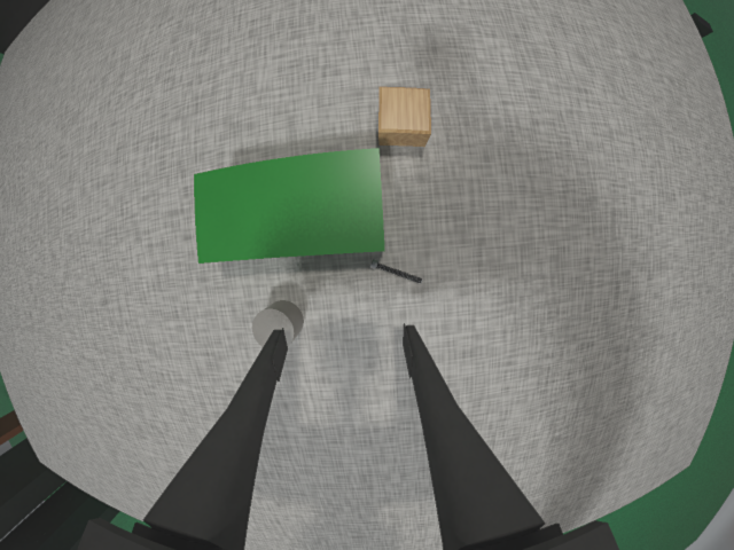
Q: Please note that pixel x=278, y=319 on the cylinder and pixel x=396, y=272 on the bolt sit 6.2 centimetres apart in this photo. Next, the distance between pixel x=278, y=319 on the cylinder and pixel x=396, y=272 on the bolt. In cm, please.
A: 6.2 cm
